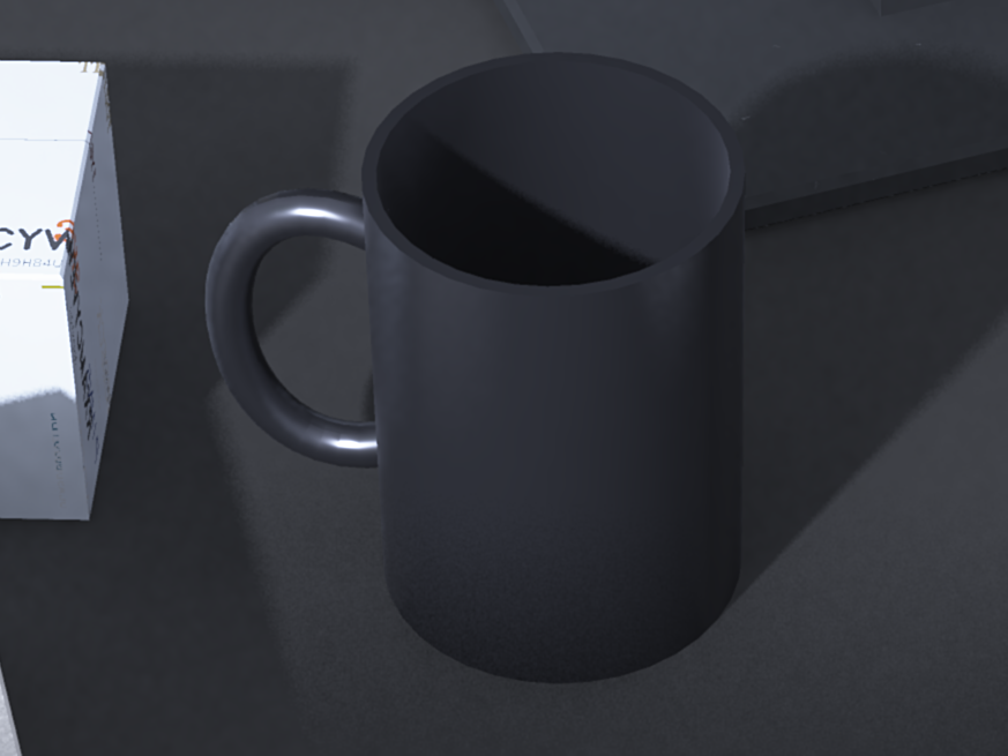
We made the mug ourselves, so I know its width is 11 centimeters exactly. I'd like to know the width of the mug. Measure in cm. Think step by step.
True size ≈ 11.0 cm (from the question)
Answer: 11.0 cm
